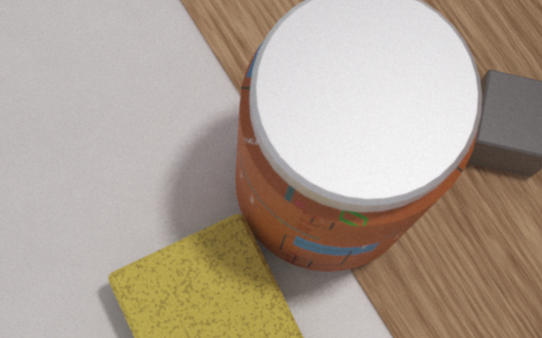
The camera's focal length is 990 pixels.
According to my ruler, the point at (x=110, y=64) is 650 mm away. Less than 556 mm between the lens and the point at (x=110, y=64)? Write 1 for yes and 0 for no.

0

